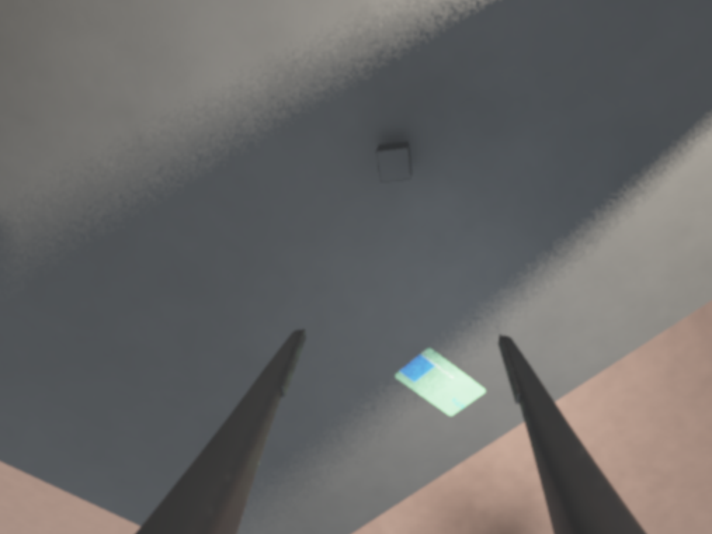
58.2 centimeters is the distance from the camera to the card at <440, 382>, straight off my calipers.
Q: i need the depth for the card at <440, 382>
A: It's 58.2 centimeters, as stated.
